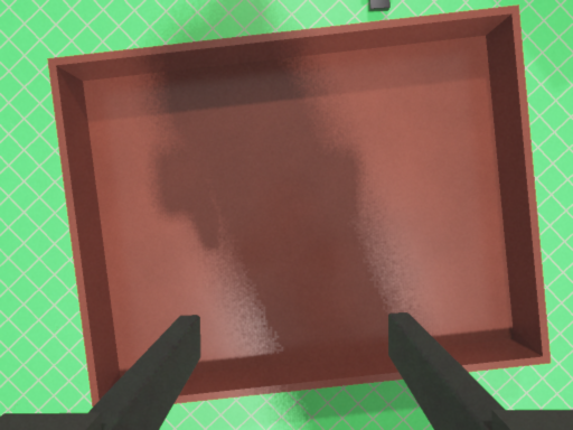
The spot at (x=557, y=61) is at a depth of 0.248 meters.
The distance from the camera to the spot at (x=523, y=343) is 0.241 meters.
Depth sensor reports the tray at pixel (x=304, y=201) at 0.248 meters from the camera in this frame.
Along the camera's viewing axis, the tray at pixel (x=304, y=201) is 0.248 meters out.
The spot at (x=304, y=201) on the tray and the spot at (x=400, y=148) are 0.066 meters apart.
